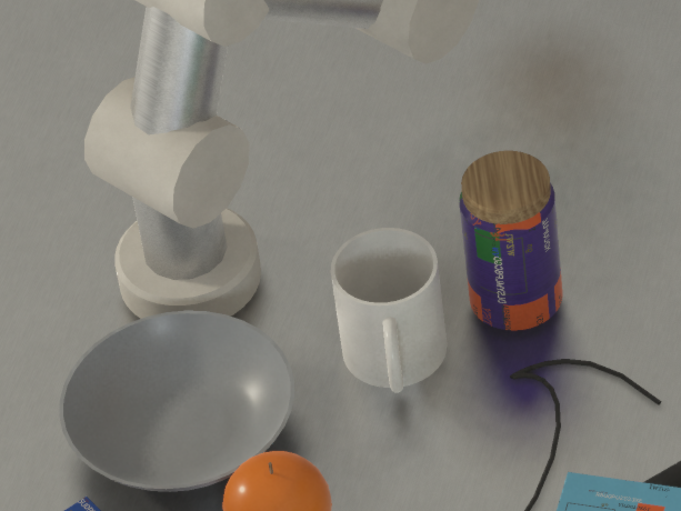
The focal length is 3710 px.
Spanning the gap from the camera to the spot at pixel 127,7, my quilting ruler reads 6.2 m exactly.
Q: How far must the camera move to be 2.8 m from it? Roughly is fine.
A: 3.4 m
